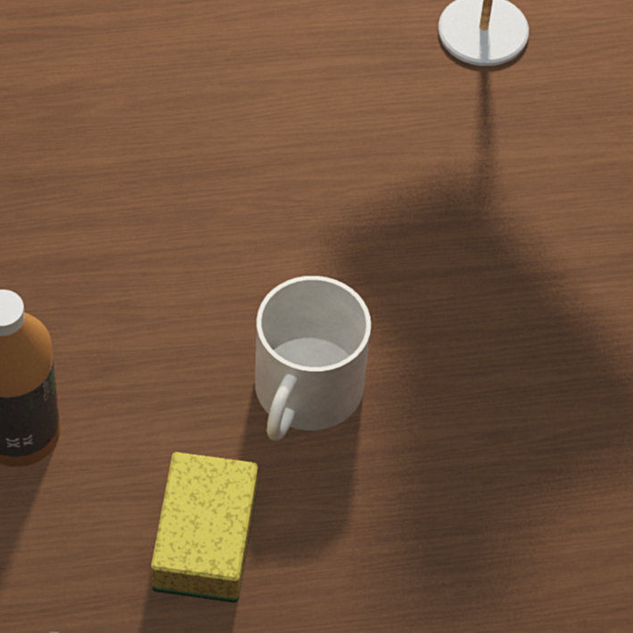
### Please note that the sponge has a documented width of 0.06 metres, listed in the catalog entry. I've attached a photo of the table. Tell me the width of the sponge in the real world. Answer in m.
0.06 metres.

